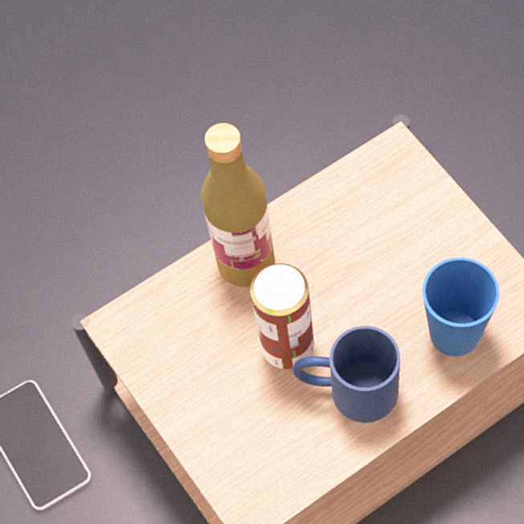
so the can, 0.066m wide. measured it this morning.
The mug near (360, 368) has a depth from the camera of 1.592m.
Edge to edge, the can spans 0.066m.
